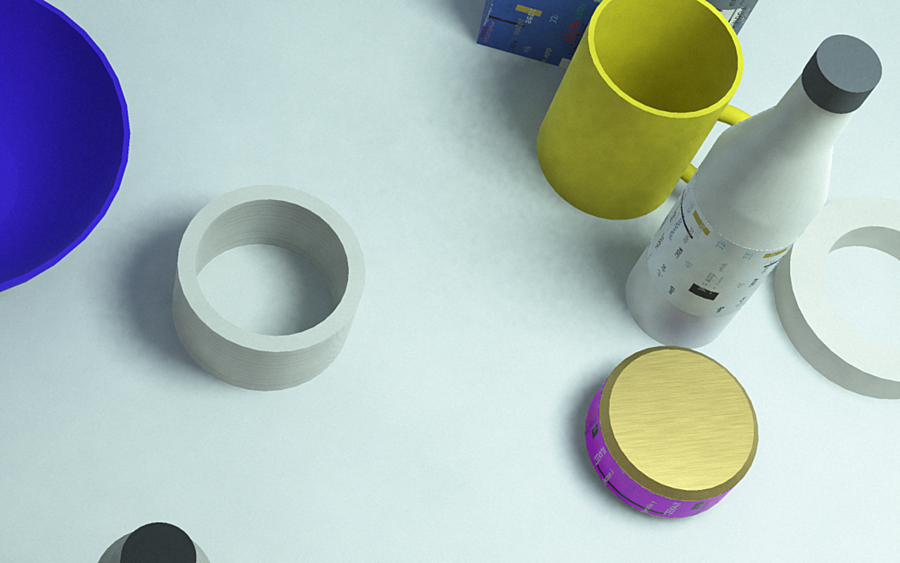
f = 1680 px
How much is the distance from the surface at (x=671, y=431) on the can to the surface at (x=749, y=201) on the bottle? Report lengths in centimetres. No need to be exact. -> 13 centimetres
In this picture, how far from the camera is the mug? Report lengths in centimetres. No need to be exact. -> 87 centimetres
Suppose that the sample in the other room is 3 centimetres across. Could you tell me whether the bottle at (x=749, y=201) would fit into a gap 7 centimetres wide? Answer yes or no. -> yes
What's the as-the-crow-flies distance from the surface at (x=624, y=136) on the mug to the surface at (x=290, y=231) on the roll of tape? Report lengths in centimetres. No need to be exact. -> 18 centimetres
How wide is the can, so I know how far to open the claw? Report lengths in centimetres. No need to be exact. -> 8 centimetres
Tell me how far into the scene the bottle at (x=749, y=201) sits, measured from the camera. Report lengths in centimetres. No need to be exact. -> 78 centimetres
